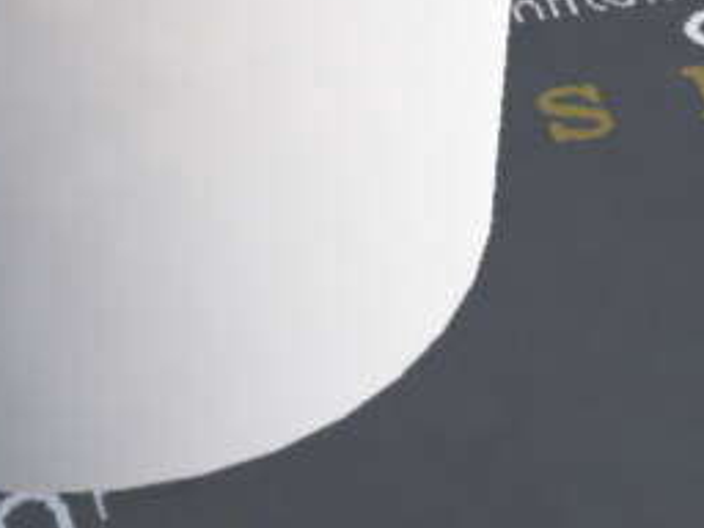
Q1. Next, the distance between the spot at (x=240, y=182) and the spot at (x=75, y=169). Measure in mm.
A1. Roughly 12 millimetres

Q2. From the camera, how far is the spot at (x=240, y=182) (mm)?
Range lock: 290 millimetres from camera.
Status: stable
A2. 290 millimetres

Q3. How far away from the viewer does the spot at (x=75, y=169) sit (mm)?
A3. Roughly 285 millimetres

